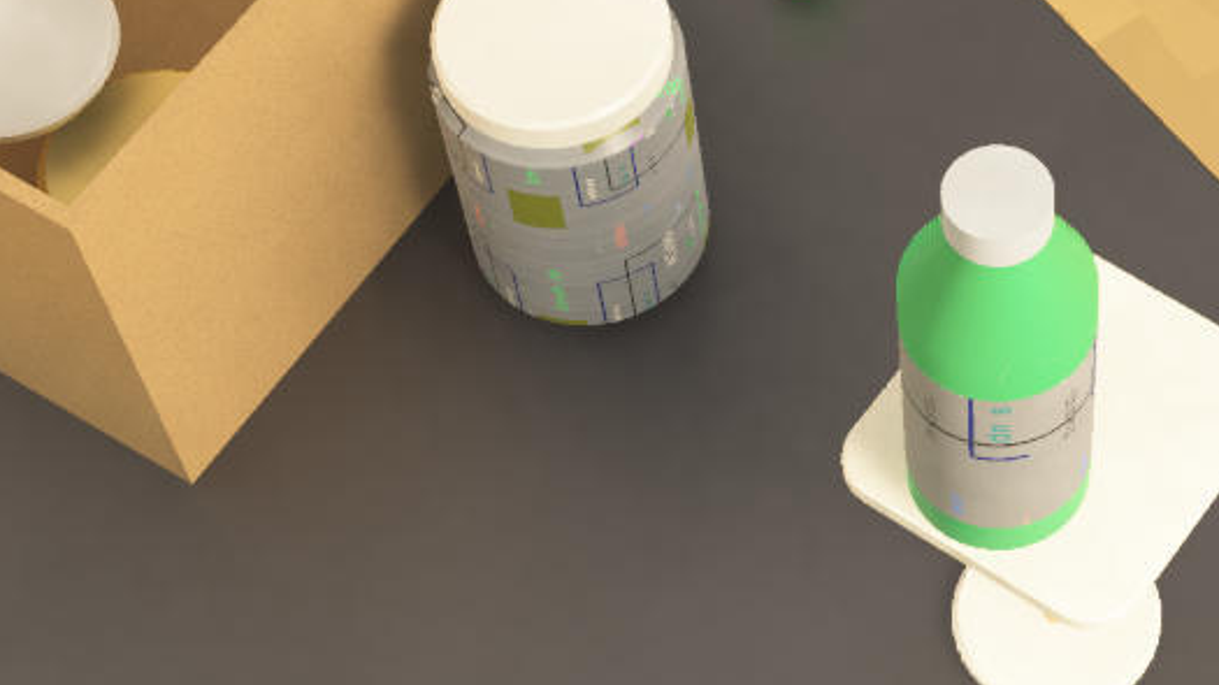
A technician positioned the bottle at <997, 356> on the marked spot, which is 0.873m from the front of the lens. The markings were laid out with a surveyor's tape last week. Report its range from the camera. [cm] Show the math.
Depth = 87.3 cm (given)
There's nothing to calculate: the depth is 87.3 cm.
